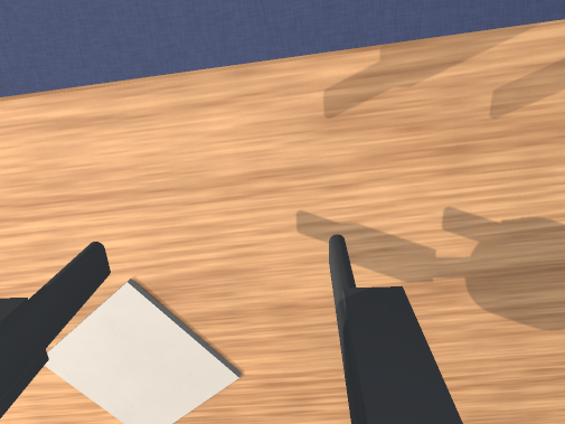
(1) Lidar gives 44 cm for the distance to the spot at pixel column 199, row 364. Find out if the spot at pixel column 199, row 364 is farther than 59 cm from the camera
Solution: No.
